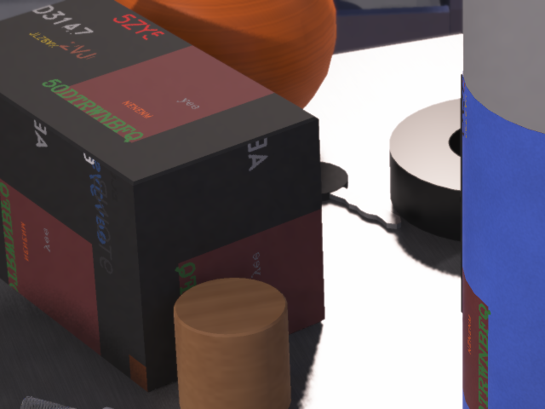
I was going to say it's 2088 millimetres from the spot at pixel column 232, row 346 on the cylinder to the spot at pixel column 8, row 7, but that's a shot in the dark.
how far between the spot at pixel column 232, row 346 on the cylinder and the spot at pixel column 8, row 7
1658 millimetres
